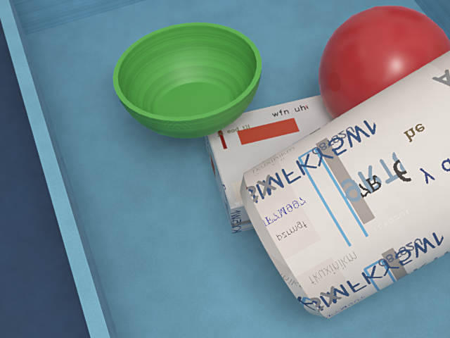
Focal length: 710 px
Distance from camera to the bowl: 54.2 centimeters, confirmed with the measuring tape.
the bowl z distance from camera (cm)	54.2
